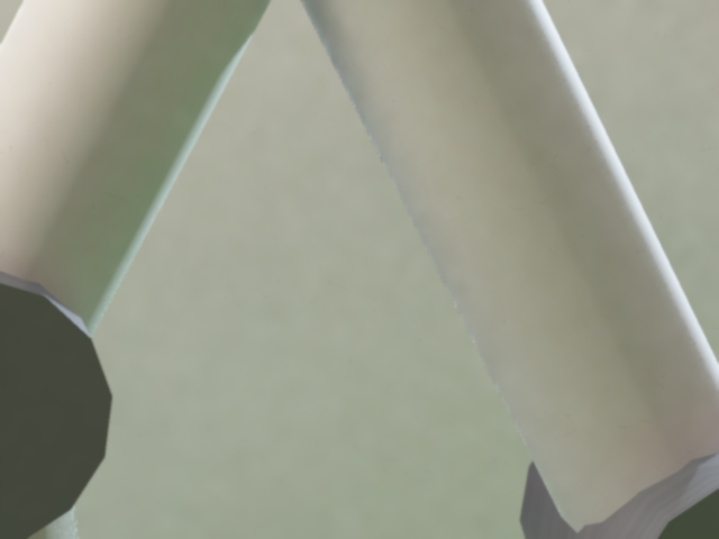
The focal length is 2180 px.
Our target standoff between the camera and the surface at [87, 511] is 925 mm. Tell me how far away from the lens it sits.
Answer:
1066 mm
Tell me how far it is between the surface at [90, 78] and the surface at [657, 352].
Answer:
167 mm
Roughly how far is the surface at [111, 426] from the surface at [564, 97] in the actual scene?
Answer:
511 mm
